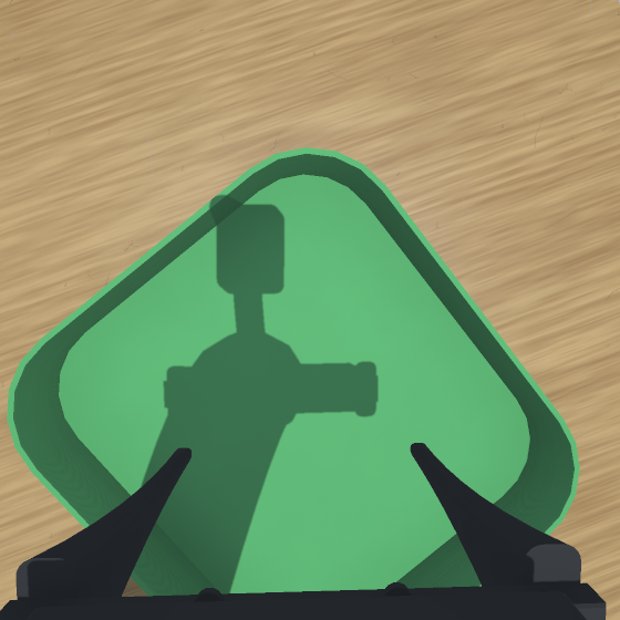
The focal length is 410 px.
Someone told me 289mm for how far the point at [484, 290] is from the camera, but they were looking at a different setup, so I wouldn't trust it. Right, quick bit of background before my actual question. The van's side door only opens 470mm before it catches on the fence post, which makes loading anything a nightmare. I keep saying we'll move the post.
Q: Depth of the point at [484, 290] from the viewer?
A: Around 237mm.
